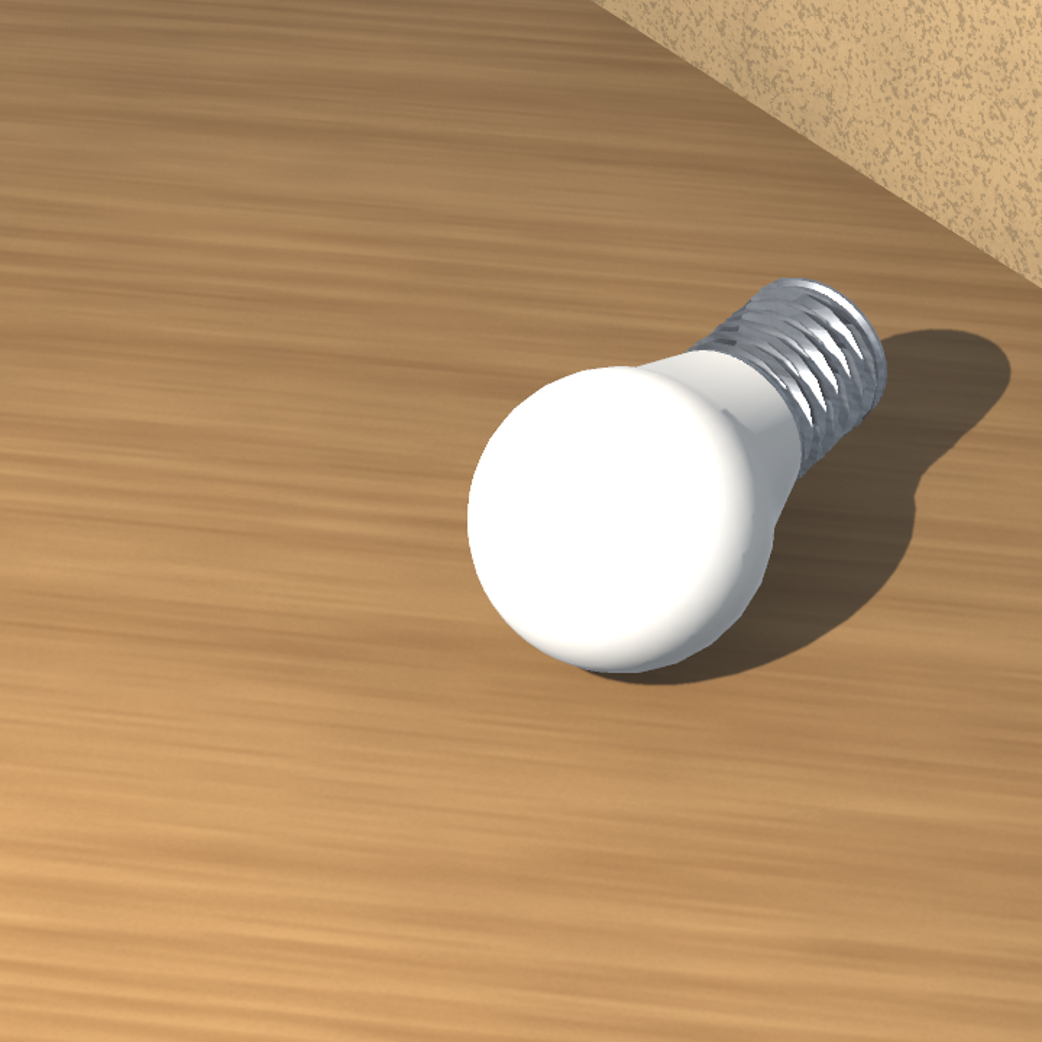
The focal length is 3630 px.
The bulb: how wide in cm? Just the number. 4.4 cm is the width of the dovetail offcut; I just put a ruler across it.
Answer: 3.8
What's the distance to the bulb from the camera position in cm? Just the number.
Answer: 50.2
